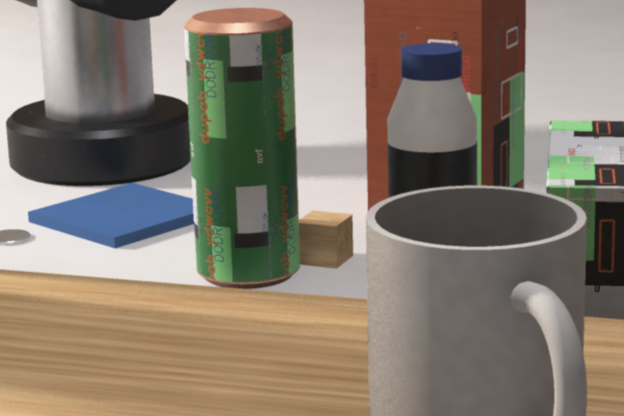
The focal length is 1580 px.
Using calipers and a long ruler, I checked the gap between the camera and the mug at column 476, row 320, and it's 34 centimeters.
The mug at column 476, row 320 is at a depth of 34 centimeters.
